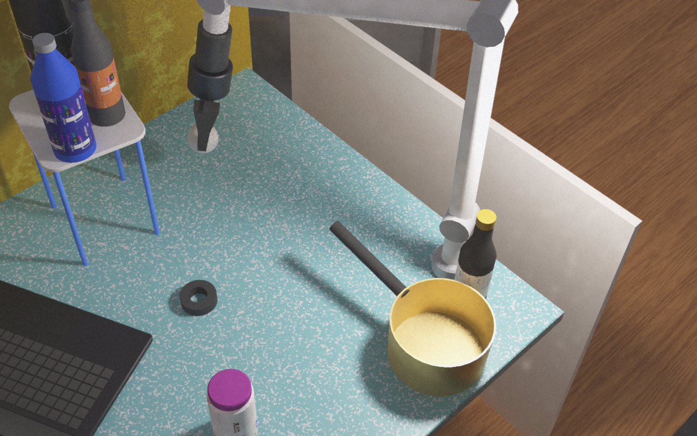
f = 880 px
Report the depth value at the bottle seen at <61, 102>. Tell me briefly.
Estimated at 1.29 meters.
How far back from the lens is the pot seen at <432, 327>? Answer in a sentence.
The camera is 1.51 meters from the pot seen at <432, 327>.
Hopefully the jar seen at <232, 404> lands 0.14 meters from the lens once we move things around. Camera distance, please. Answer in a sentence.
The jar seen at <232, 404> sits about 1.26 meters away.
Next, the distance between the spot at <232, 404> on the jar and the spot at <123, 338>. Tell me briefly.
Around 0.3 meters.
